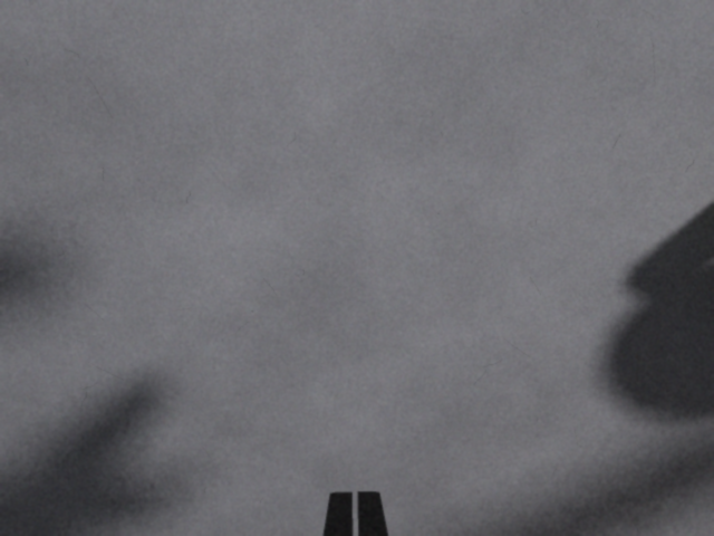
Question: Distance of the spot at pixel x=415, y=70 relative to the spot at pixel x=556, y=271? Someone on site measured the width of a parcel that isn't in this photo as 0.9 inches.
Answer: Just about 3.9 inches.

